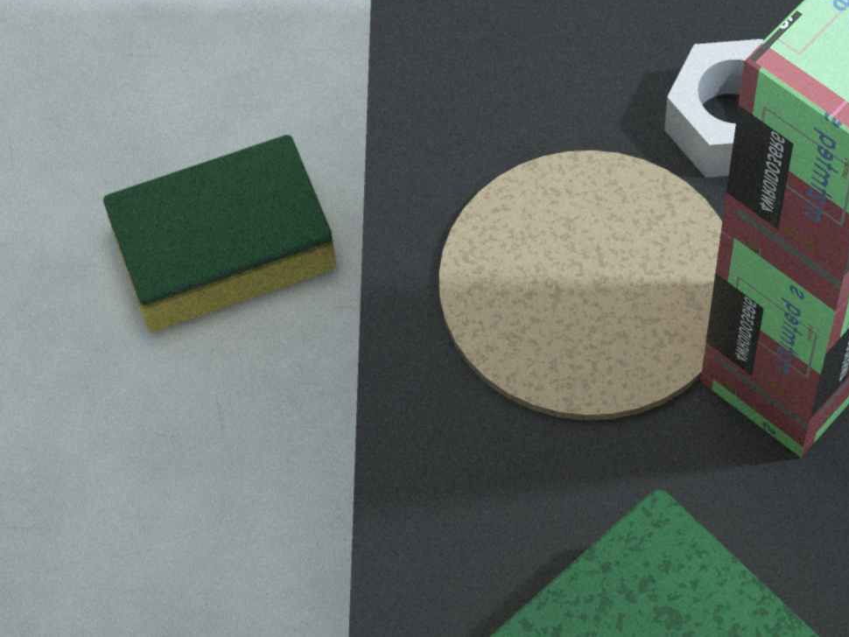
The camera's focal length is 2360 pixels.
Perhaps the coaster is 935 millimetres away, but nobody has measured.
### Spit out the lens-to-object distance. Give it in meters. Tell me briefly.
Estimated at 0.741 m.

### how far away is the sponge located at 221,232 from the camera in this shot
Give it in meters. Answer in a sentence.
I'd say 1.033 m.

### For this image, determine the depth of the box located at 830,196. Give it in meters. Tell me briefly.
Roughly 0.591 m from the viewpoint.

